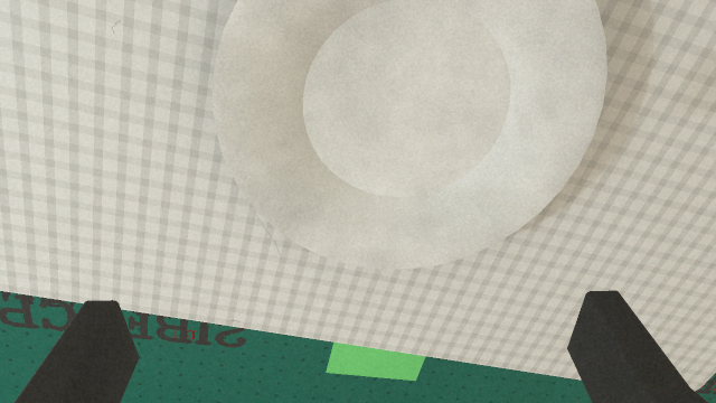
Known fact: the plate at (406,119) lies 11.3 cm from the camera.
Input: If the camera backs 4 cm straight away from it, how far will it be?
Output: 15.3 cm
